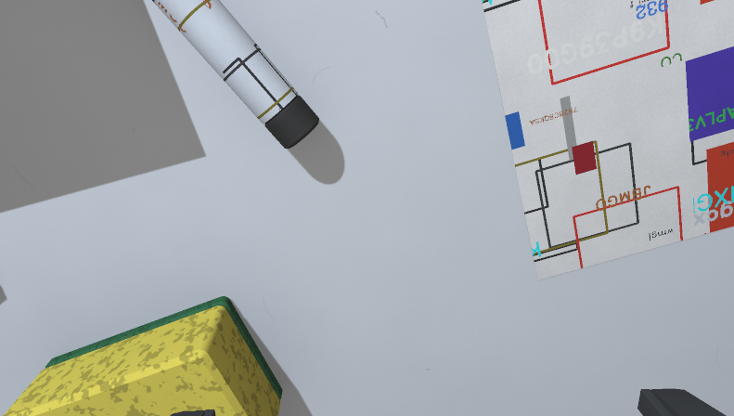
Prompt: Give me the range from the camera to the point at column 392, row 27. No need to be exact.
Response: about 16 cm

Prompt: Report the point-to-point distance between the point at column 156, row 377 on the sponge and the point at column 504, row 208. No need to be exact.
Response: about 14 cm

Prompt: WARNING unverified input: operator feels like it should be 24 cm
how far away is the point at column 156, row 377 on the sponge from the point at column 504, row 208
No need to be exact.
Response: about 14 cm

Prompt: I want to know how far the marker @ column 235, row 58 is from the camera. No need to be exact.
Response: about 15 cm

